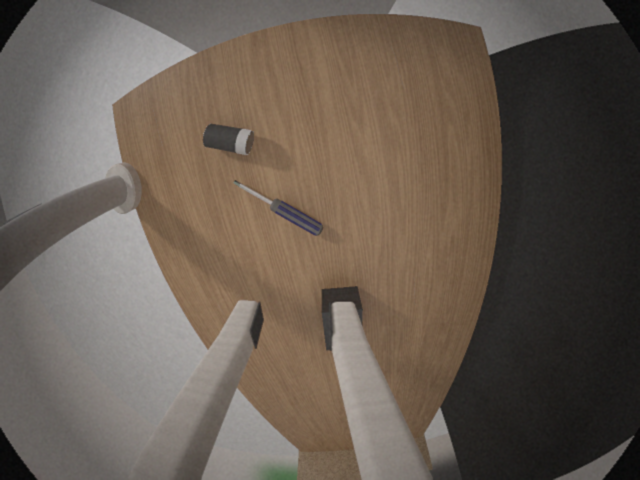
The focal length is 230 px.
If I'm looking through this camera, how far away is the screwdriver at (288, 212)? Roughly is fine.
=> Roughly 30 cm
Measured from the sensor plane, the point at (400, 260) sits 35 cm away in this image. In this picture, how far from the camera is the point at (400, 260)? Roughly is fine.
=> 35 cm
